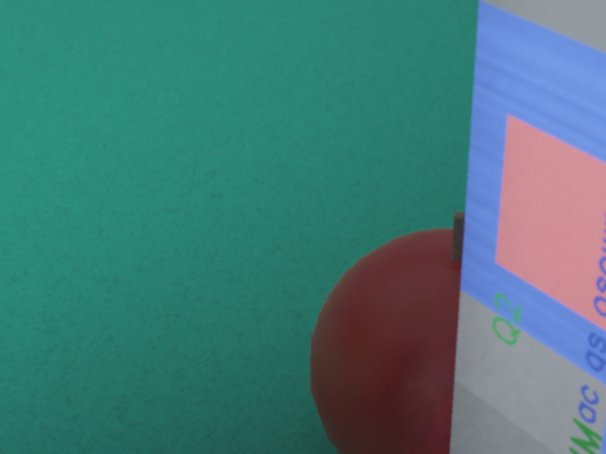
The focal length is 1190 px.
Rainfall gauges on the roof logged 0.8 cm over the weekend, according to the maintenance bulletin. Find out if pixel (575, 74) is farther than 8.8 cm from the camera yes
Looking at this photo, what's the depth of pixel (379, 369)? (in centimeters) about 22.6 cm
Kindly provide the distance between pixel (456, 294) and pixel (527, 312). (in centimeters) about 7.4 cm
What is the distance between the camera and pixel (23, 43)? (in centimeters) about 46.2 cm
